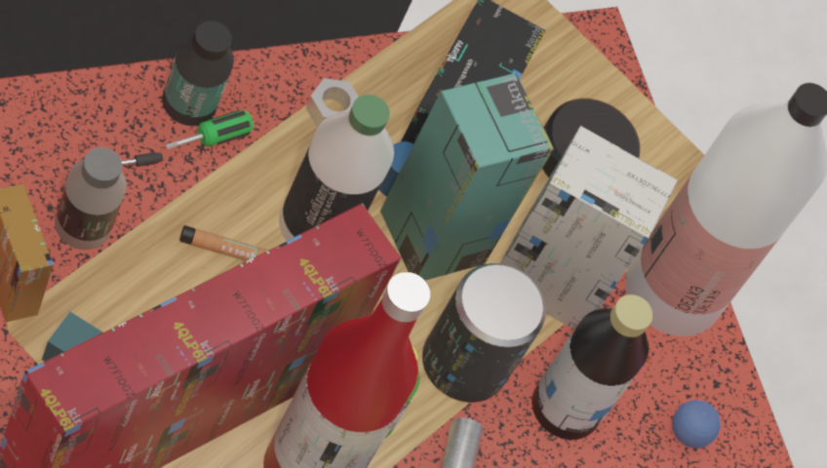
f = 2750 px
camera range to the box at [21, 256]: 2.1 meters.
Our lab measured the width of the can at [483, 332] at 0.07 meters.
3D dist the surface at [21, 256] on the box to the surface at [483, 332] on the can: 0.35 meters.
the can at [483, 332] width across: 0.07 meters.
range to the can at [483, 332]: 2.1 meters.
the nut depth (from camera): 2.29 meters.
